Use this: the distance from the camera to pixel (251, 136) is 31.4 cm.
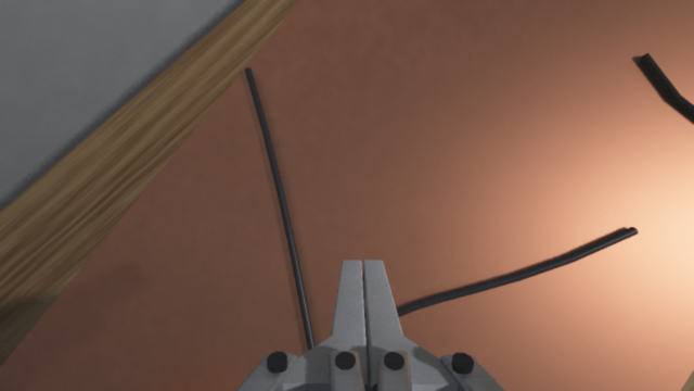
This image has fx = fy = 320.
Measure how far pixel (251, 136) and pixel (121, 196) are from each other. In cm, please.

Roughly 14.1cm

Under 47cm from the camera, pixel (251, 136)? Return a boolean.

True

